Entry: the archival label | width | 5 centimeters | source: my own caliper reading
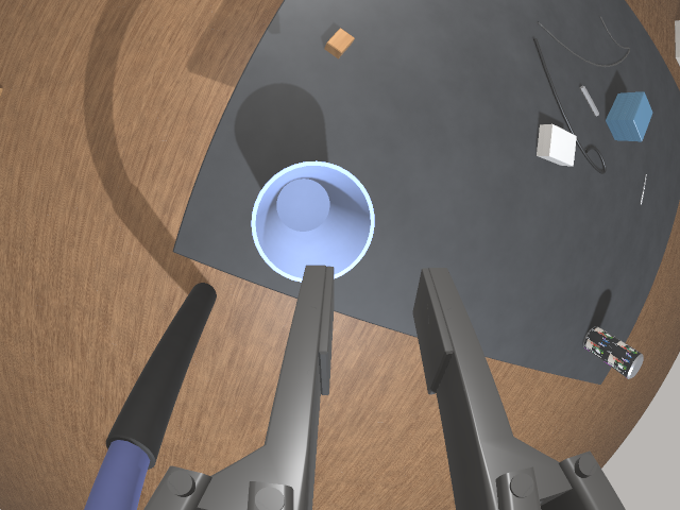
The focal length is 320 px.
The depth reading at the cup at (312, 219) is 33.4 centimeters.
